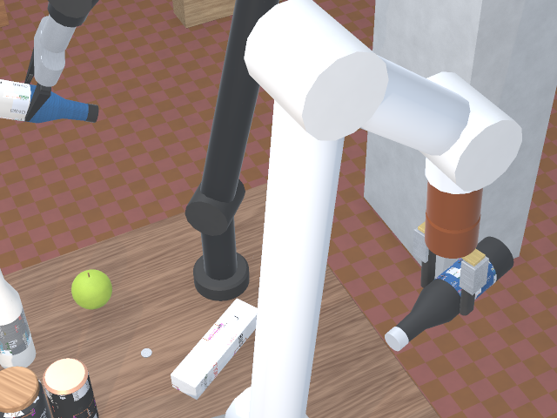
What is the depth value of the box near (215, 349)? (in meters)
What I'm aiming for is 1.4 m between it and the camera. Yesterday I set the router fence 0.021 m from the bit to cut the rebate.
1.6 m
